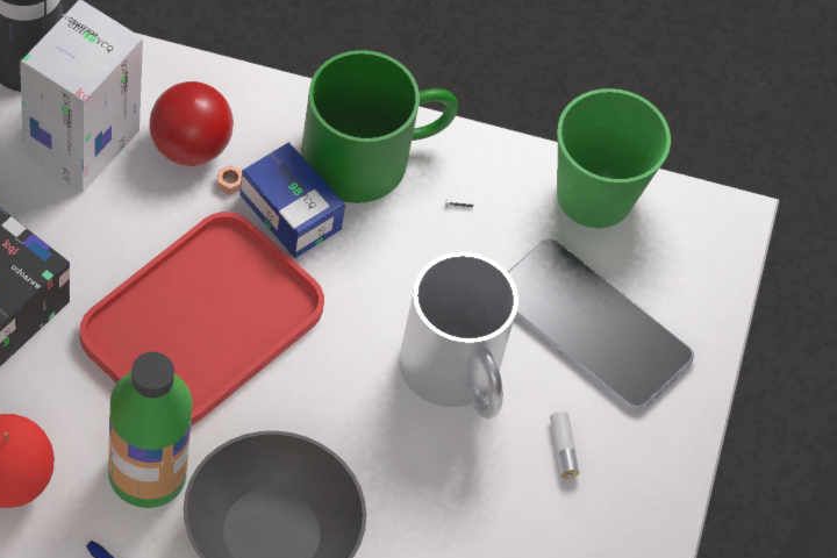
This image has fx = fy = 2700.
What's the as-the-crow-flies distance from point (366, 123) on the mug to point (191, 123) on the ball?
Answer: 16 centimeters.
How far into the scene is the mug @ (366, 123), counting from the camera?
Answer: 217 centimeters.
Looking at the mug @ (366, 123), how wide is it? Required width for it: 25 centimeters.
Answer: 10 centimeters.
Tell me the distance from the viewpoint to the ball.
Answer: 210 centimeters.
